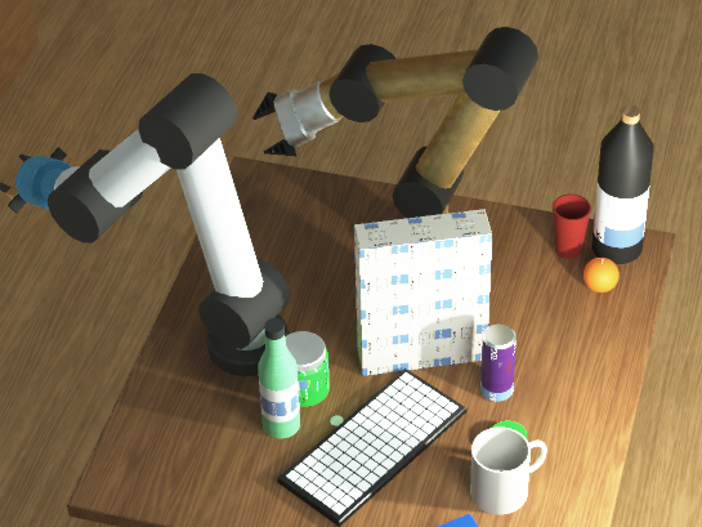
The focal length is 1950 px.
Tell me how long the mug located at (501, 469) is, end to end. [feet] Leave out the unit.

0.4

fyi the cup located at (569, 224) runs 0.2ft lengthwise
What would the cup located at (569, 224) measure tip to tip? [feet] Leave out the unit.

0.2

